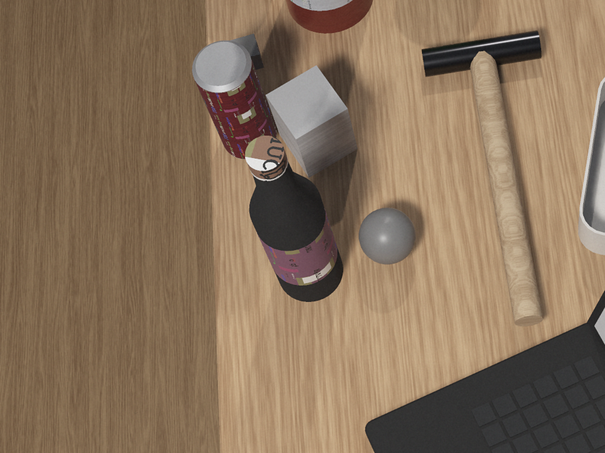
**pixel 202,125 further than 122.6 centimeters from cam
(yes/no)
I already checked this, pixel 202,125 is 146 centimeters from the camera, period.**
Yes.

